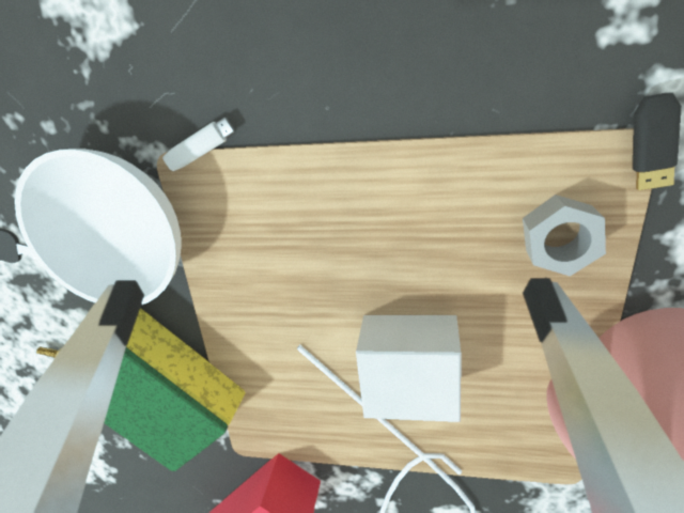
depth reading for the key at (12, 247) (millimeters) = 285
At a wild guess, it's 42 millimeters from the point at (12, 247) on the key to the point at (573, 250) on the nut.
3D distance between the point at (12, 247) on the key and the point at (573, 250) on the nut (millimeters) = 338
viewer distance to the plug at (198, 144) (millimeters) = 225
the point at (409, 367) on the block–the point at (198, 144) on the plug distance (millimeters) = 160
